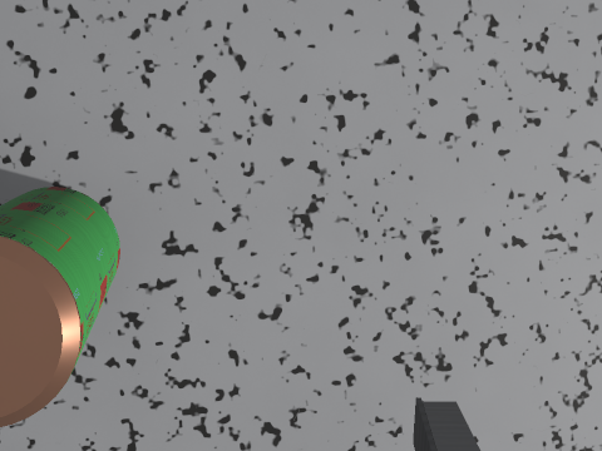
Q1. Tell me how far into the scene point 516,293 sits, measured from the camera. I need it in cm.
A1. 36.5 cm.

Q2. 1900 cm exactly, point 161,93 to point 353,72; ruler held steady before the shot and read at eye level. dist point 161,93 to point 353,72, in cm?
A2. I think there's been a mix-up: it looks like 8.1 cm, not 1900 cm.

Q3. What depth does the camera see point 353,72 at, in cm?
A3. 34 cm.

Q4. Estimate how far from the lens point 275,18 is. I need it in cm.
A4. 33.2 cm.

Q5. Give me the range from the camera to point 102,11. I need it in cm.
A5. 32.2 cm.

